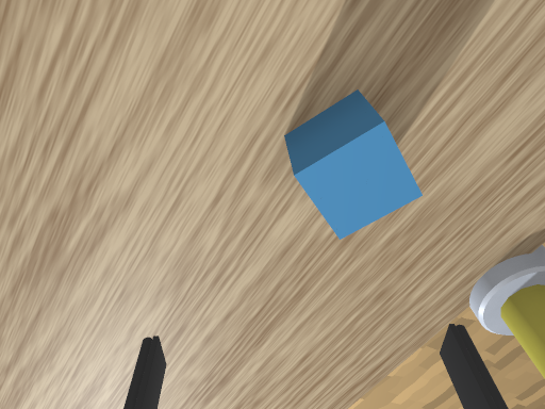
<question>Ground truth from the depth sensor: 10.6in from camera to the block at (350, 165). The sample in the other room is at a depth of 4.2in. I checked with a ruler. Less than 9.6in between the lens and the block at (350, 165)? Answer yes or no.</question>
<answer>no</answer>
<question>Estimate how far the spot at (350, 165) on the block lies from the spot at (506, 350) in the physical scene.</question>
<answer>~83.8in</answer>
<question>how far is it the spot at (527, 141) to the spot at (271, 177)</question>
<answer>~8.8in</answer>
